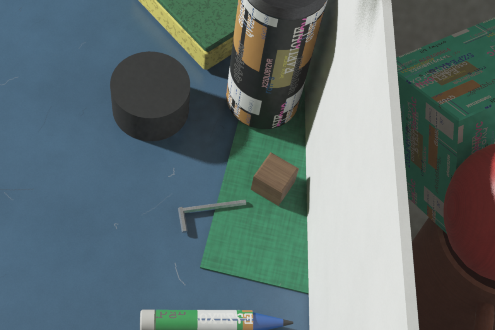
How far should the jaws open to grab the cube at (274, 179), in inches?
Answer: 1 inch
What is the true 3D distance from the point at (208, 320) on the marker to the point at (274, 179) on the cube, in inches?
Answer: 4.1 inches
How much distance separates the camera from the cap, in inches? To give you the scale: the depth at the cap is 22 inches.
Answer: 22 inches
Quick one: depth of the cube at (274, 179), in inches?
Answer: 21.5 inches
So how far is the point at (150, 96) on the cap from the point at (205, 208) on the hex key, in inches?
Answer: 3.3 inches
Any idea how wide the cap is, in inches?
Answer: 2.1 inches
